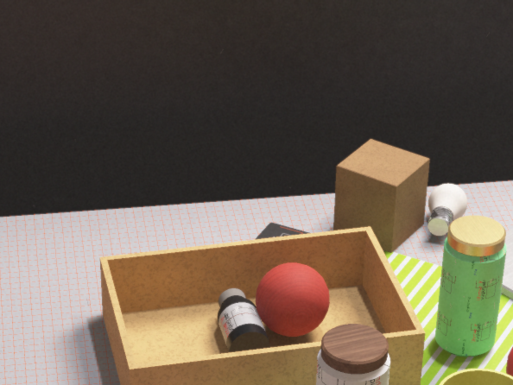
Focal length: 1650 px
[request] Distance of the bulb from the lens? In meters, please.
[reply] Depth: 1.91 m.
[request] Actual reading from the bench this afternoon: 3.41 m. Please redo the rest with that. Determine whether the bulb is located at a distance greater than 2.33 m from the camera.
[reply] Yes
